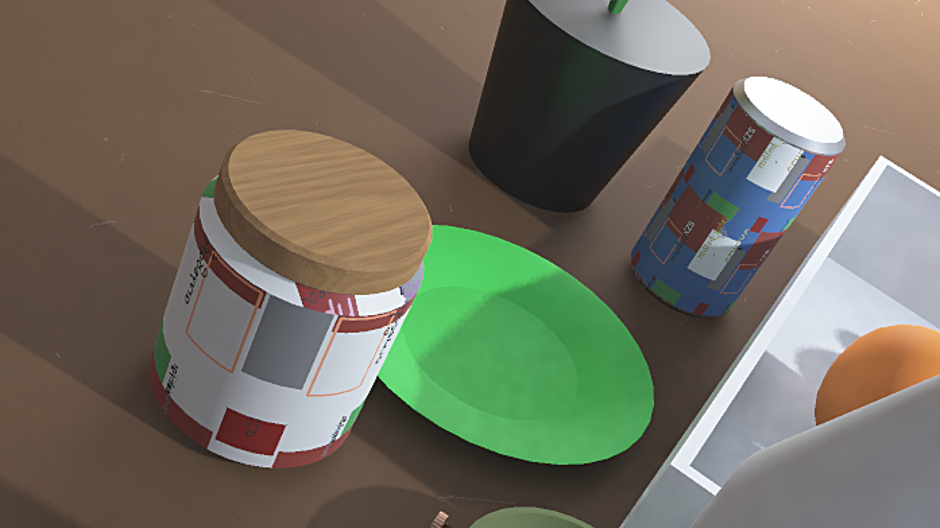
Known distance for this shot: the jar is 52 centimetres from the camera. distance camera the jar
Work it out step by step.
Distance from the camera ≈ 52.0 cm (from the question)
So the depth is 52.0 cm.
